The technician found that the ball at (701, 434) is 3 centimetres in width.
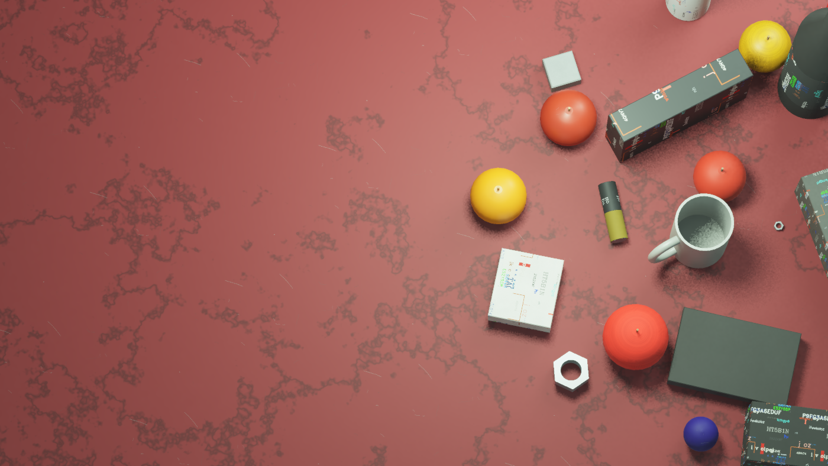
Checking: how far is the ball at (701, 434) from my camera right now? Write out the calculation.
Actual size = 3.0 cm (given)
Edge pixels: (685, 426), (716, 441)
Size in pixels = √((716 - 685)² + (441 - 426)²) = 34 px
Focal length ≈ 2340 px
Depth = focal length · actual size / size in pixels = 2340 · 3.0 / 34 = 206.5 cm
